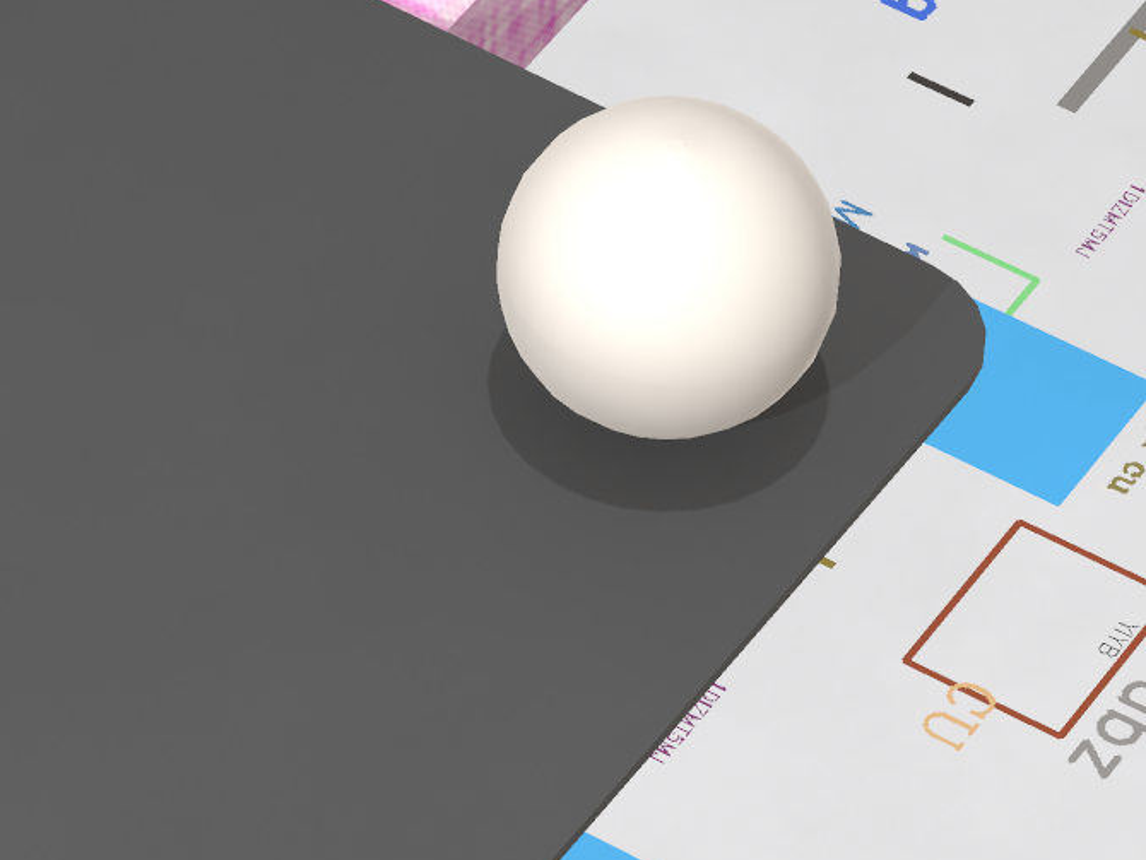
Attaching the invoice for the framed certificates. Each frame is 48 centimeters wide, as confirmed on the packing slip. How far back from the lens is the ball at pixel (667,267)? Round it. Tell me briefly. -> Maybe 107 centimeters.
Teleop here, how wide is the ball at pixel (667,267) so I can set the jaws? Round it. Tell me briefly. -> It's about 4 centimeters across.
